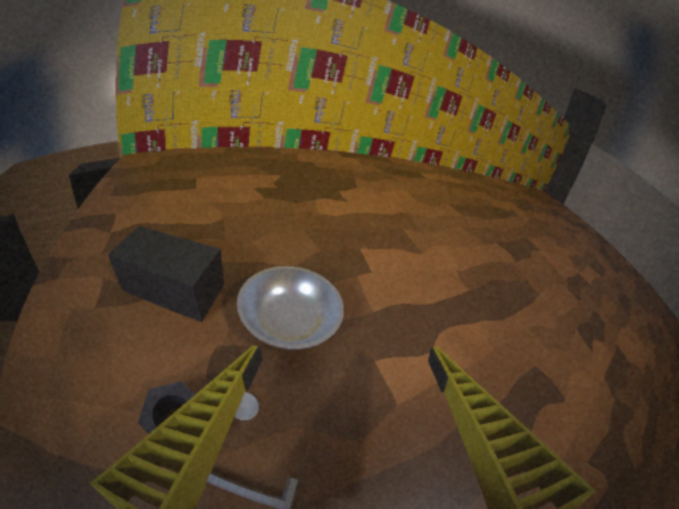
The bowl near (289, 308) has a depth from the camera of 208 millimeters.
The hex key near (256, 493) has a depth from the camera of 95 millimeters.
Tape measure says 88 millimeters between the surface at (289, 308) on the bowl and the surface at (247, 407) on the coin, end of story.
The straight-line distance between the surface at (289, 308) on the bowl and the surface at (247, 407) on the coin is 88 millimeters.
